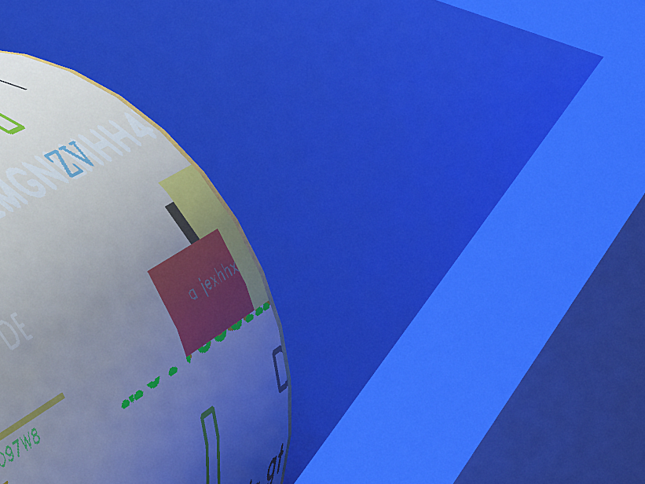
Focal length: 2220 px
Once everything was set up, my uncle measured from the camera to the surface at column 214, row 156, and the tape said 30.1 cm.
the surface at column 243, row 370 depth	23.9 cm.
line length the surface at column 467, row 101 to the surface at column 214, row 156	4.5 cm.
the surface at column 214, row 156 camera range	30.1 cm.
